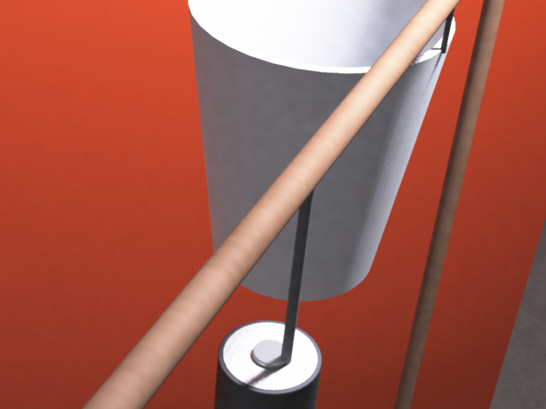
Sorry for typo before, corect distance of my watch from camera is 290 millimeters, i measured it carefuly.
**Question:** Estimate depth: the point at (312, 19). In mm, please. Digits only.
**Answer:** 380

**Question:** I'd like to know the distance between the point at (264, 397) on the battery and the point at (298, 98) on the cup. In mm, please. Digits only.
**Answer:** 98

